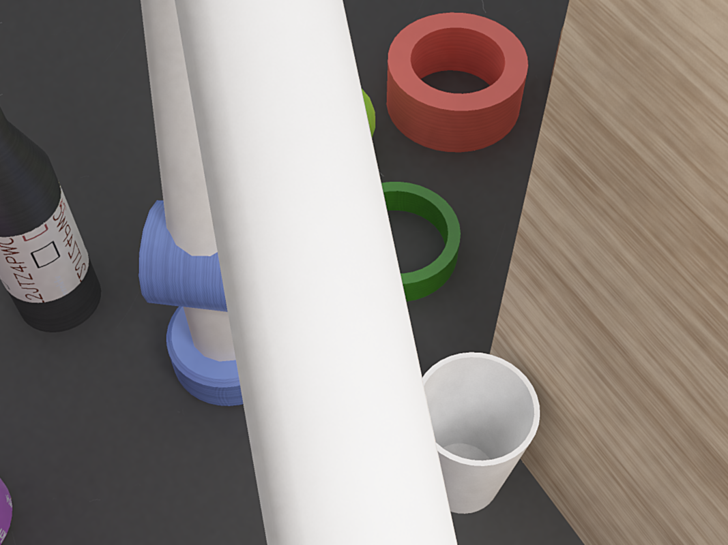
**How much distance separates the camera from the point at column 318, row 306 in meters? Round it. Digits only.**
0.24

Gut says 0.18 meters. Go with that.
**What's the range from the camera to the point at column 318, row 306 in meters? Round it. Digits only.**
0.24

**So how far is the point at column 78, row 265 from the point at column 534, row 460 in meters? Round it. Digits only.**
0.33

